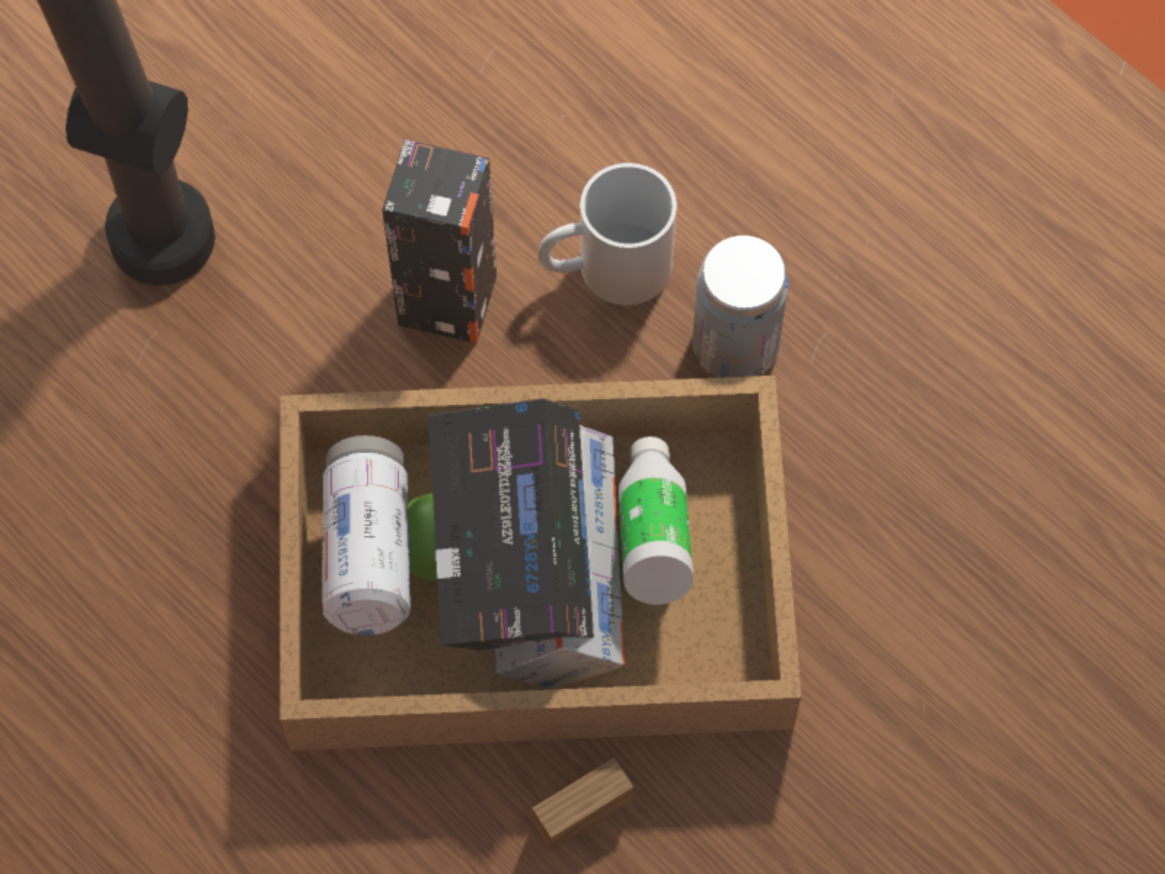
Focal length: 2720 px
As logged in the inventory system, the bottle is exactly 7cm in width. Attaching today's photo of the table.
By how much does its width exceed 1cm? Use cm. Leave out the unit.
6

